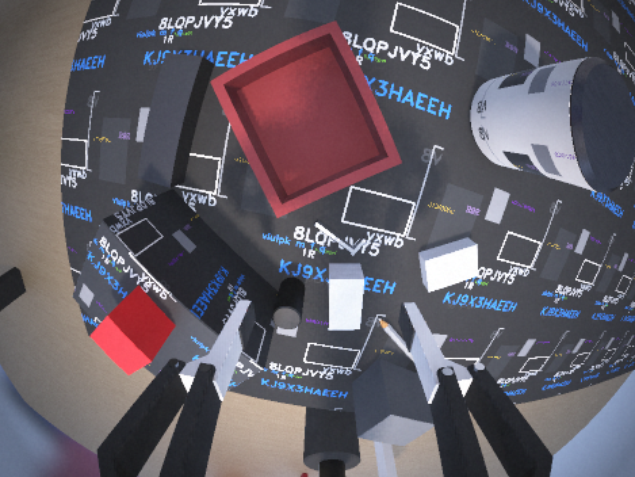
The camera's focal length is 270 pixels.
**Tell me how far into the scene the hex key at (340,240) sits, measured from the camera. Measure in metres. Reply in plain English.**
The hex key at (340,240) has a depth from the camera of 0.205 m.

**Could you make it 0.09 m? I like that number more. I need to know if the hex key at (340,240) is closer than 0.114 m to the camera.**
No

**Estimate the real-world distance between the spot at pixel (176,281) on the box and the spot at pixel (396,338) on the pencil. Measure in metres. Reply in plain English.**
A straight line from the spot at pixel (176,281) on the box to the spot at pixel (396,338) on the pencil would be 0.195 m long.

